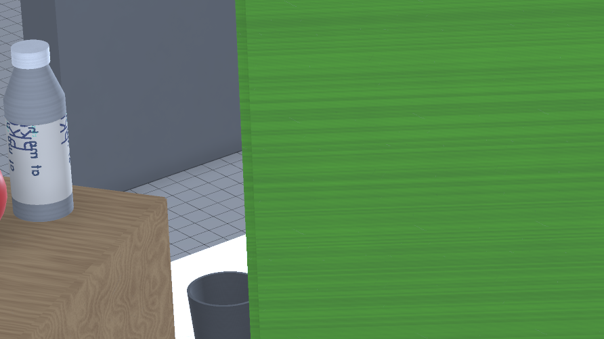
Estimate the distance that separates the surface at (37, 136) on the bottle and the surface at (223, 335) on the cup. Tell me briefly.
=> 1.5 feet
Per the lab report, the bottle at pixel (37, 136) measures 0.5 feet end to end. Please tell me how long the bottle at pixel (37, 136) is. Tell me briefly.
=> 0.5 feet end to end.
